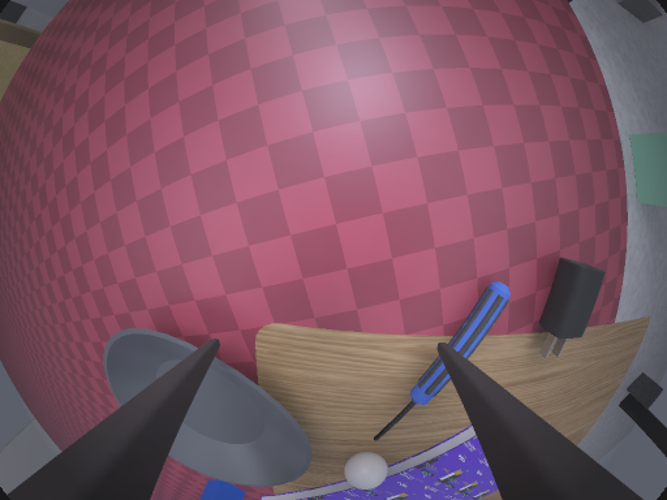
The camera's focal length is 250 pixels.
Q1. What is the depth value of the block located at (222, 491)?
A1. around 15 centimetres

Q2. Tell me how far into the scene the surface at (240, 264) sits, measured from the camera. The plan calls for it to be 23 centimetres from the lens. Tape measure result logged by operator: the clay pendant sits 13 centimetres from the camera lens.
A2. around 11 centimetres

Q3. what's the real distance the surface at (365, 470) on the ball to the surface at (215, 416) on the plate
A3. around 10 centimetres

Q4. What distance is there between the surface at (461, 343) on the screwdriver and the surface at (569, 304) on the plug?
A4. around 6 centimetres

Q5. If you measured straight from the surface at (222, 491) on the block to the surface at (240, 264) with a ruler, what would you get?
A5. around 23 centimetres

